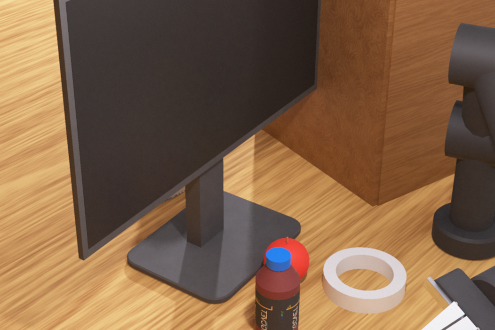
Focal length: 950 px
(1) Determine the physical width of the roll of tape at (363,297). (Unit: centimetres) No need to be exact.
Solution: 11 cm
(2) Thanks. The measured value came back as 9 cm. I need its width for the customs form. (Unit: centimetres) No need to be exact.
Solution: You said it's 9 cm.
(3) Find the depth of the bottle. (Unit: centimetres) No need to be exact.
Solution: That's 95 cm.
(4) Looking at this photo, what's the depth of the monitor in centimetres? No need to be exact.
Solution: The camera is 98 cm from the monitor.
